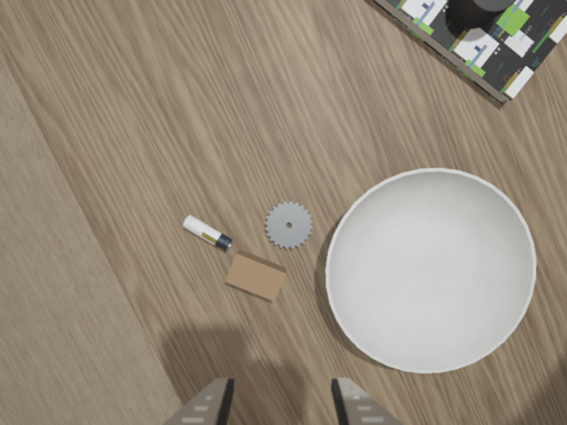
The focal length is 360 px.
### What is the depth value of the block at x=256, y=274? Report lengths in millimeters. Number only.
353

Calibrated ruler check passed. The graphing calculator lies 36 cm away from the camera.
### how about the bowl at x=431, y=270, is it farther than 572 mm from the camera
no

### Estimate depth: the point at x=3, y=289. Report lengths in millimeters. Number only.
1220

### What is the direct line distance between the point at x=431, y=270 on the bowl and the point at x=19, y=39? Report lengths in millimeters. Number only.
470

